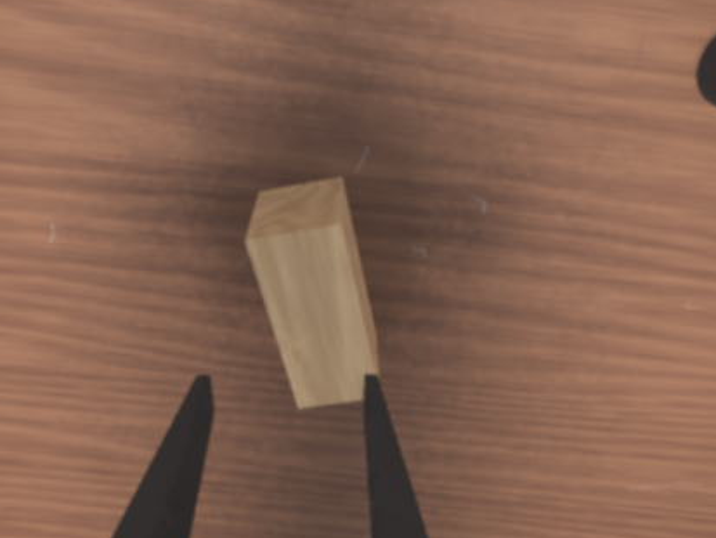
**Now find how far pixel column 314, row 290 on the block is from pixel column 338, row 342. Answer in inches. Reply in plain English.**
The vector from pixel column 314, row 290 on the block to pixel column 338, row 342 has a length of 0.7 inches.

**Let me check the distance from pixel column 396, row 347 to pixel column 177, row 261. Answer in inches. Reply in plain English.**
Going straight from pixel column 396, row 347 to pixel column 177, row 261 covers 3.1 inches.

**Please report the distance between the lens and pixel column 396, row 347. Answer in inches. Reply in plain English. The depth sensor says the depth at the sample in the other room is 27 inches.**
Relative to the camera, pixel column 396, row 347 sits at a depth of 8.2 inches.

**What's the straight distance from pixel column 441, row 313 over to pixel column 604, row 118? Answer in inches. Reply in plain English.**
A string stretched from pixel column 441, row 313 to pixel column 604, row 118 would measure 3 inches.

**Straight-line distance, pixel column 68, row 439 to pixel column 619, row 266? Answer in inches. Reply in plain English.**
Measured in 3D, the distance from pixel column 68, row 439 to pixel column 619, row 266 is 8.1 inches.

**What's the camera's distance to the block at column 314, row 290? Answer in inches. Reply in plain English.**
In camera coordinates, the block at column 314, row 290 has a depth of 6.3 inches.

